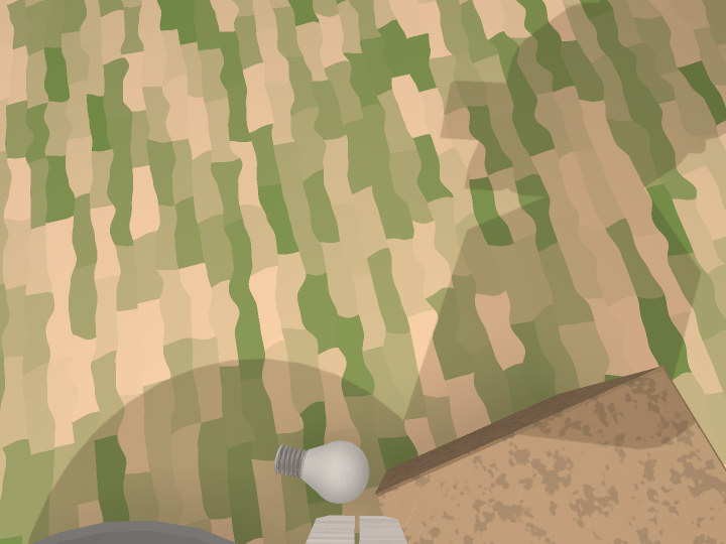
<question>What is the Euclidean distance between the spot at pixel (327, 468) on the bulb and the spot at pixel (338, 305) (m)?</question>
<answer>roughly 0.075 m</answer>
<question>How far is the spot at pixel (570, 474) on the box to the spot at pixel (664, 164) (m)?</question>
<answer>Approximately 0.19 m.</answer>
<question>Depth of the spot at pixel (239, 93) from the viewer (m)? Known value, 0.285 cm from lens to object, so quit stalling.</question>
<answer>It looks closer to 0.285 m, so I'd double-check that 0.285 cm.</answer>
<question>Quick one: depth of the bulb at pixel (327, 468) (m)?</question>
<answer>Estimated at 0.199 m.</answer>
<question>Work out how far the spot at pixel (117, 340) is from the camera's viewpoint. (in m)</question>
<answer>Depth: 0.246 m.</answer>
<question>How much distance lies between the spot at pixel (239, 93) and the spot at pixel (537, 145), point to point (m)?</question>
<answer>I'd say 0.164 m.</answer>
